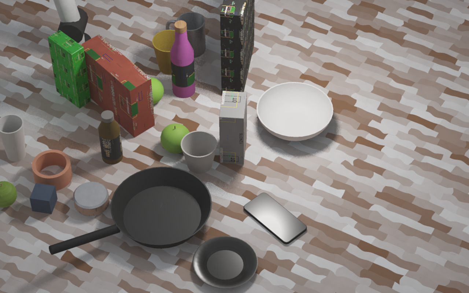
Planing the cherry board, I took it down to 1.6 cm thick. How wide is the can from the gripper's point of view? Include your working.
Depth ≈ 276.1 cm
Endpoints: (73, 201), (108, 195)
Size in pixels = √((108 − 73)² + (201 − 195)²) = 36 px
Focal length ≈ 1160 px
True size = depth × size in pixels / focal length = 276.1 × 36 / 1160 = 8.6 cm
